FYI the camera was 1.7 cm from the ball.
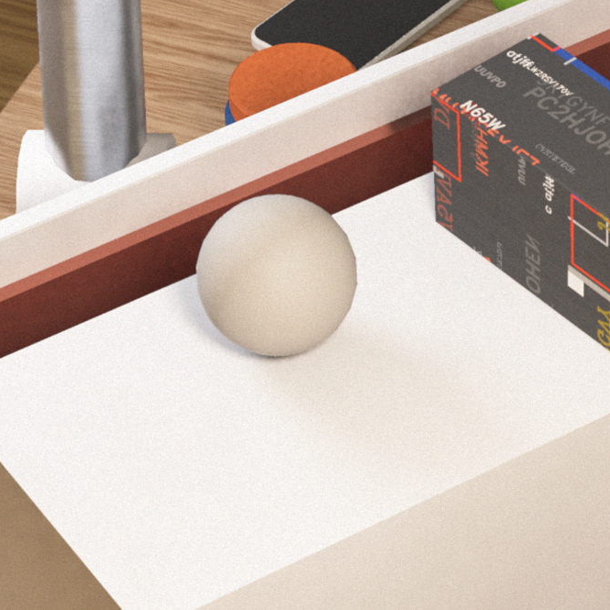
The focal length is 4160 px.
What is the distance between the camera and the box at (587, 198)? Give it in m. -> roughly 1.7 m
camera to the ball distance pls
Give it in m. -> Roughly 1.69 m. The 1.7 cm figure must have the wrong number or unit.
